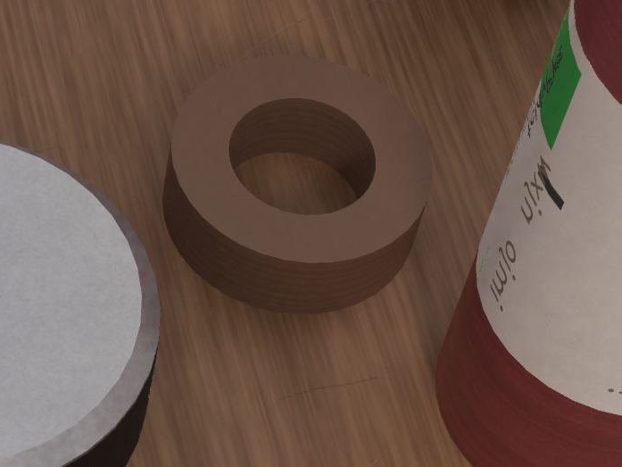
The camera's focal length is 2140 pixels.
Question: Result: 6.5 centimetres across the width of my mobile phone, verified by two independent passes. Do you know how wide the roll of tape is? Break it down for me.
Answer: Depth ~ 45.6 cm
Endpoints: (170, 150), (420, 218)
Size in pixels = sqrt((420 - 170)**2 + (218 - 150)**2) = 259 px
Real size = depth * size in pixels / focal length = 45.6 * 259 / 2140 = 5.5 cm
